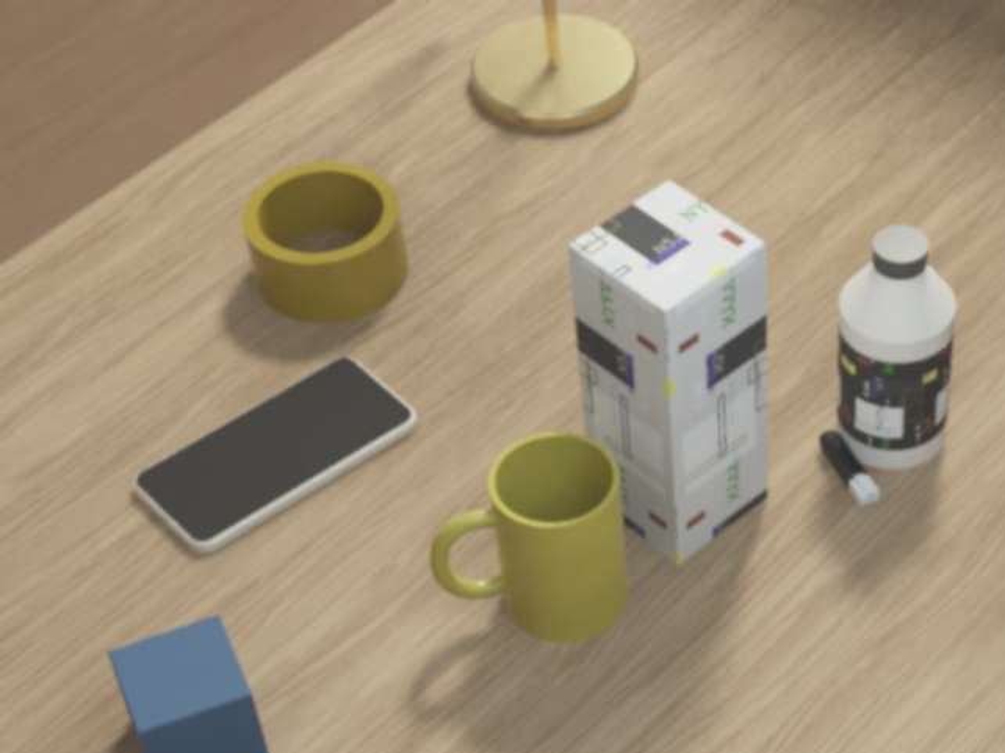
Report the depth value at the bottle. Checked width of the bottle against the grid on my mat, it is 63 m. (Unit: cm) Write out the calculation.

63 m can't be right, so I'll go by the picture.
True size ≈ 6.3 cm
Edge pixels: (838, 345), (952, 349)
Apparent size = √((952 − 838)² + (349 − 345)²) = 114 px
Focal length ≈ 2350 px
Depth = focal length × true size ÷ apparent size = 2350 × 6.3 ÷ 114 = 129.9 cm
